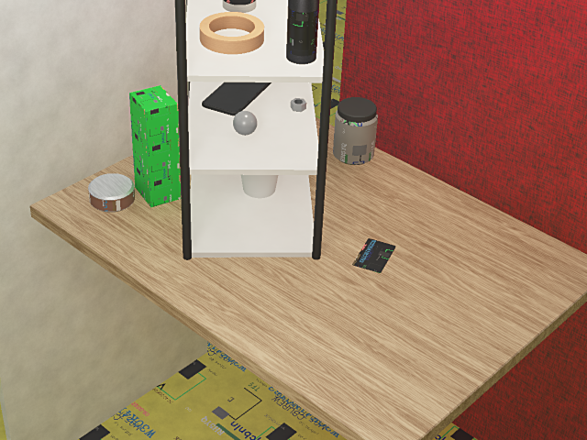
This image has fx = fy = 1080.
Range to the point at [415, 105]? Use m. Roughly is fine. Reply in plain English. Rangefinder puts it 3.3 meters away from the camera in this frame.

The depth at the point at [415, 105] is 3.3 meters.

